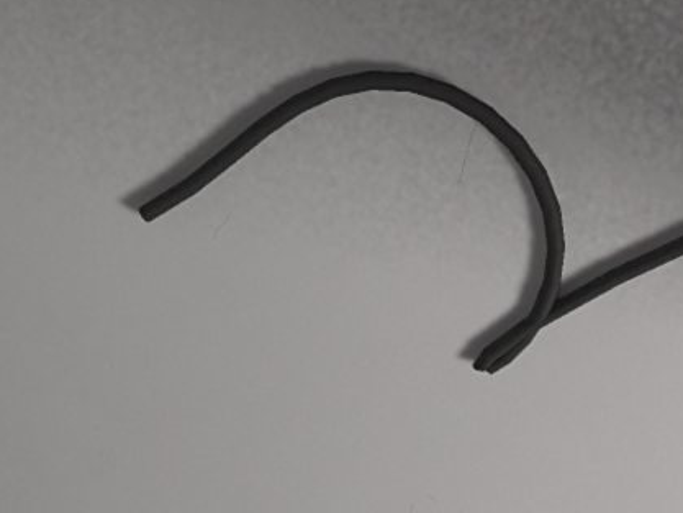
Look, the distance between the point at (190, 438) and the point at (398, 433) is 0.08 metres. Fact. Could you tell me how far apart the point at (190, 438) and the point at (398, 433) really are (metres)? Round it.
0.08 metres.
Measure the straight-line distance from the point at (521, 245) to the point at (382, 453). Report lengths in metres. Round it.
0.1 metres.
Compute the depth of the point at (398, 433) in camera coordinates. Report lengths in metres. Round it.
0.32 metres.
